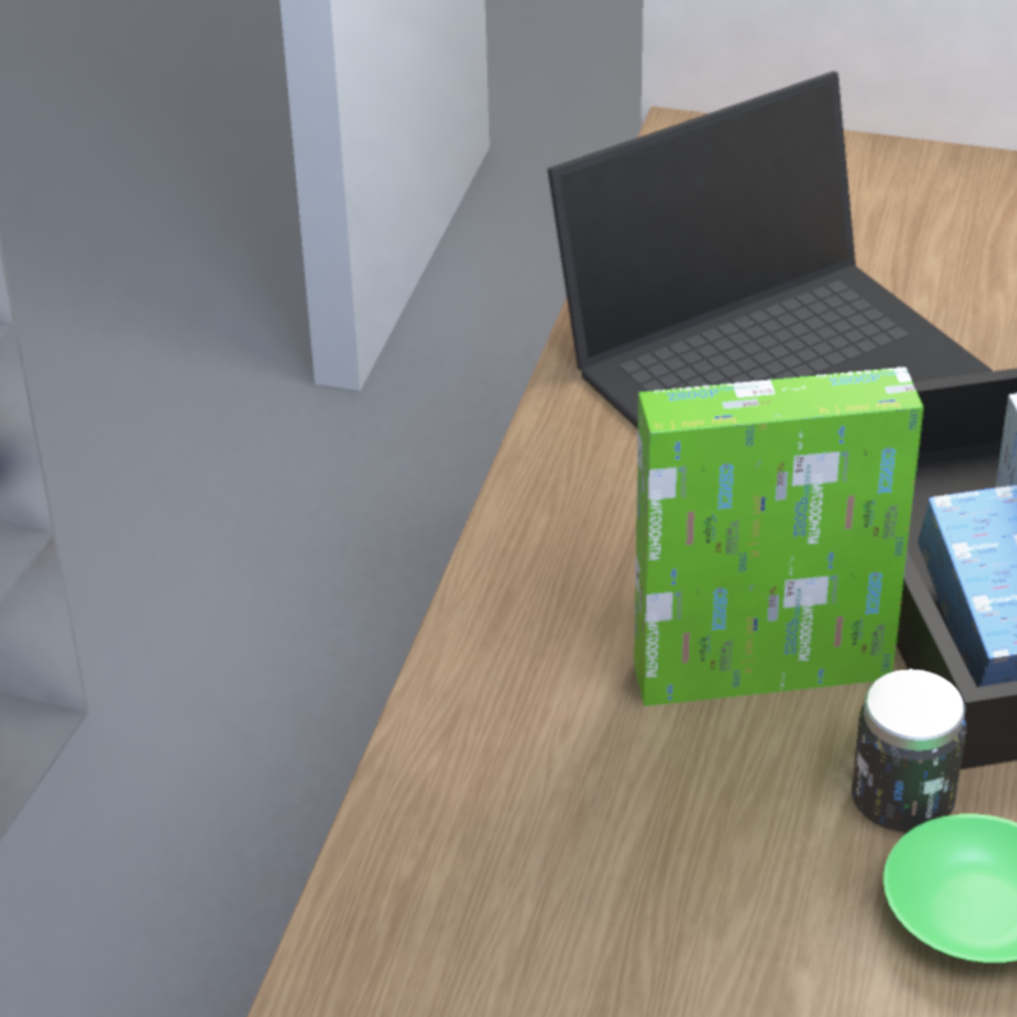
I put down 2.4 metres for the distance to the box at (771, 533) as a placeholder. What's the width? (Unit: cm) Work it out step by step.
Depth ≈ 182.8 cm
Edges: (636, 536), (906, 536)
Size in the image = 906 − 636 = 270 px
Focal length ≈ 2370 px
Real size = depth × size in the image / focal length = 182.8 × 270 / 2370 = 20.8 cm
